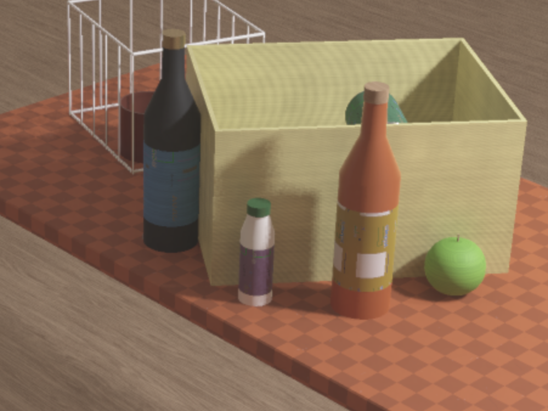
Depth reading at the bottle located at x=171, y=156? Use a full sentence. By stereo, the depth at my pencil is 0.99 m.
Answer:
The bottle located at x=171, y=156 sits 2.11 m from the camera.
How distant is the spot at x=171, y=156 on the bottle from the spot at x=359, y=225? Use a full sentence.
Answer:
The 3D distance between the spot at x=171, y=156 on the bottle and the spot at x=359, y=225 comes to 0.29 m.
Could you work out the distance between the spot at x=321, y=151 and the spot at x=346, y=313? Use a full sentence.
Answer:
A string stretched from the spot at x=321, y=151 to the spot at x=346, y=313 would measure 0.21 m.
